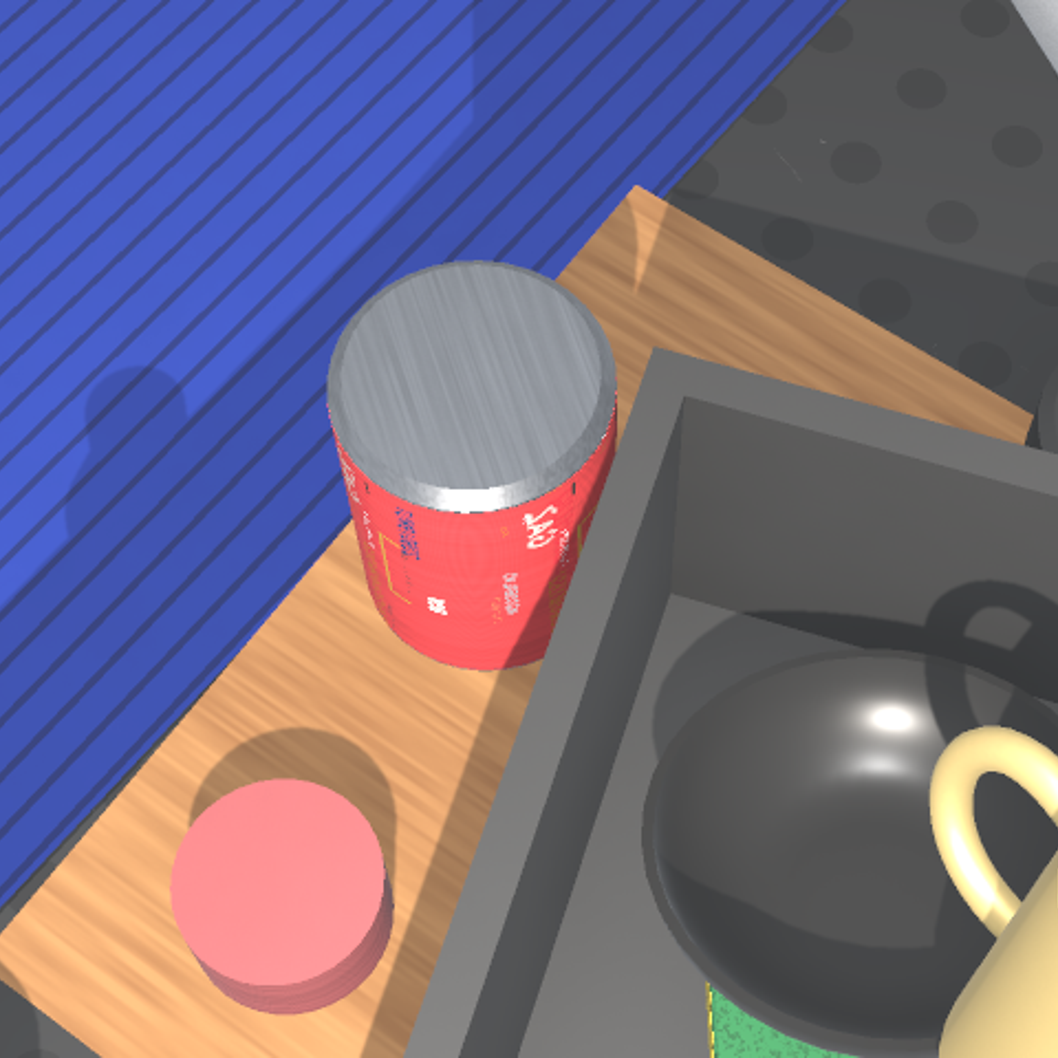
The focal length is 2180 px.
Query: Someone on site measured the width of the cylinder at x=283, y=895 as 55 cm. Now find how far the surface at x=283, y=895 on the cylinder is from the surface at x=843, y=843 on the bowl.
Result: Roughly 149 mm.
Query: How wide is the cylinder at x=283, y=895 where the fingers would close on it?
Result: About 55 mm, going by the photo. Is 55 cm a typo?
